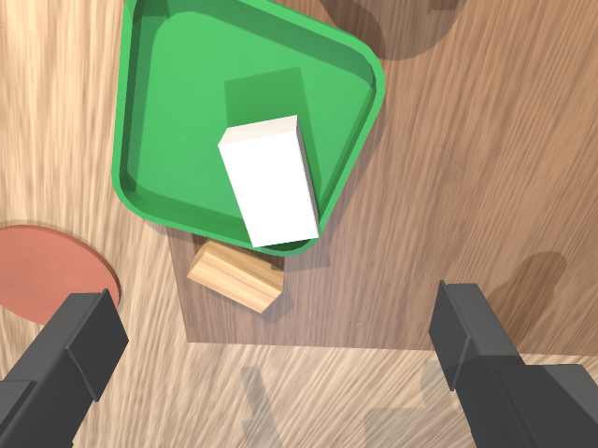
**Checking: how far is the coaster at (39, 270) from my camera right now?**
23.2 cm, roughly.

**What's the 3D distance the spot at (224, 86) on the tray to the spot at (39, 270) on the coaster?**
About 16.8 cm, straight-line.

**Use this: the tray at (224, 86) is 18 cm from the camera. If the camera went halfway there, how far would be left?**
Going by the figure you gave, it's 9 cm.

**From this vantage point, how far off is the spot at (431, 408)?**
The depth is 34.1 cm.

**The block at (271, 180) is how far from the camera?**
17.9 cm from the camera.

